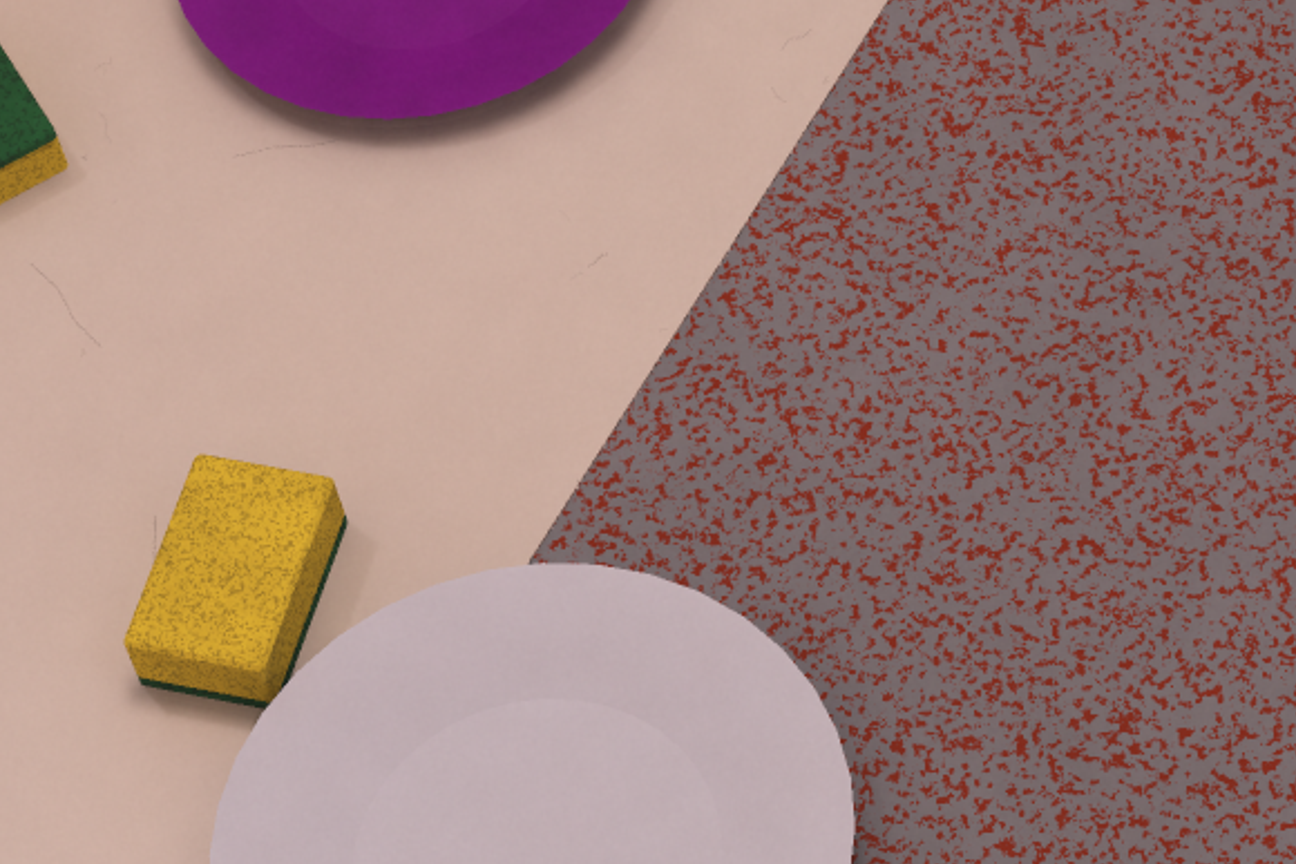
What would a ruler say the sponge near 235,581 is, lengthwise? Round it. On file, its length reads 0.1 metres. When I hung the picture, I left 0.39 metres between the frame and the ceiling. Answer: The stated value is 0.1 metres.
